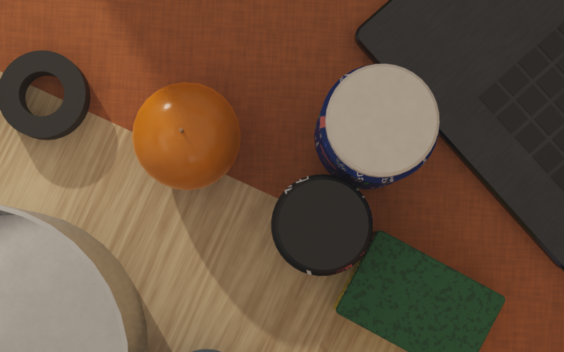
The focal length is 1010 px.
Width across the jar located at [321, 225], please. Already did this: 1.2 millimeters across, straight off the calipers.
That 1.2 millimeters doesn't fit this picture. I'd estimate 65 millimeters.

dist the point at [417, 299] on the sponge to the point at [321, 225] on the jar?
Straight line: 105 millimeters.

